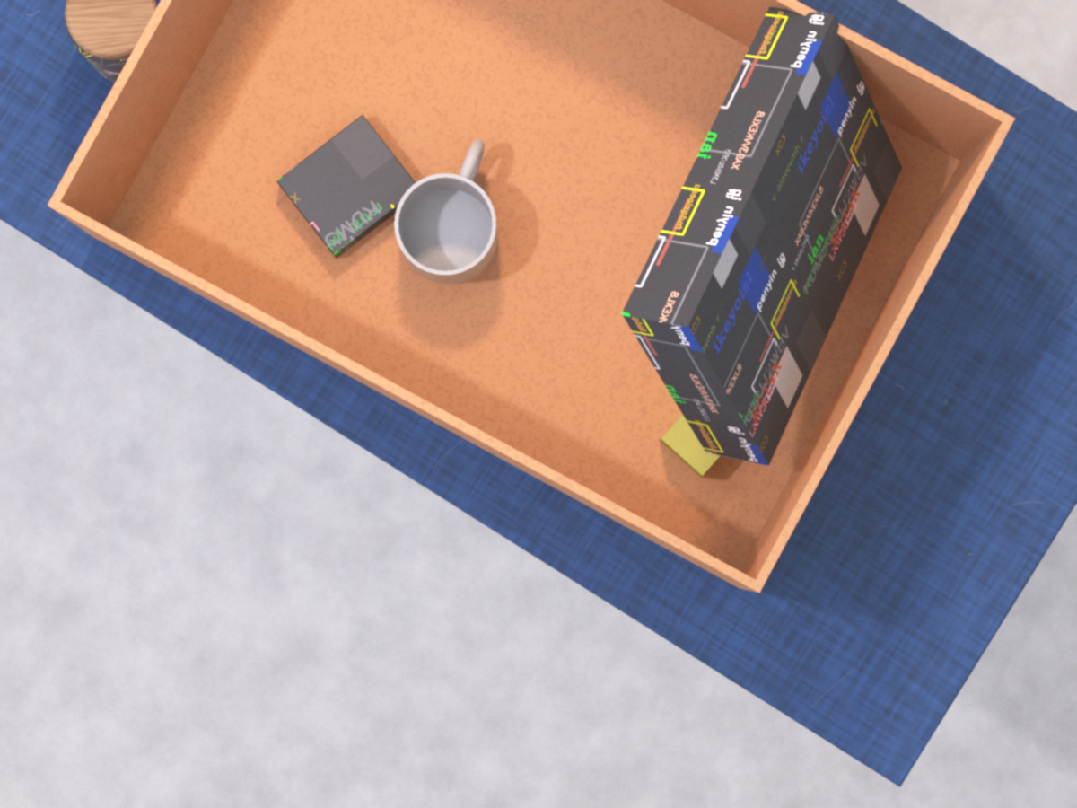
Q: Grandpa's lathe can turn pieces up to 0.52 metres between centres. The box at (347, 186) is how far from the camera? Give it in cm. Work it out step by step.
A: Actual size ≈ 8.8 cm
Opposite edges: (306, 219), (392, 153)
Apparent size = √((392 - 306)² + (219 - 153)²) = 108 px
Focal length ≈ 2880 px
Distance from the camera = focal length · actual size / apparent size = 2880 · 8.8 / 108 = 234.7 cm
